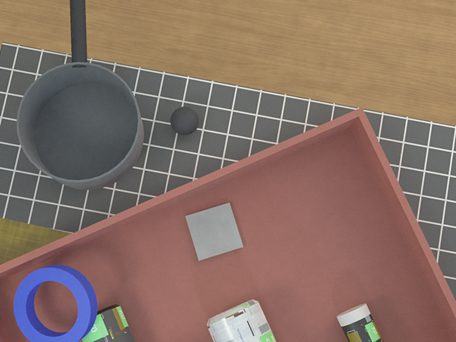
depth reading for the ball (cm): 113.8
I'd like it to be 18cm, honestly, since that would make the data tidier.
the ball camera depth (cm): 113.8
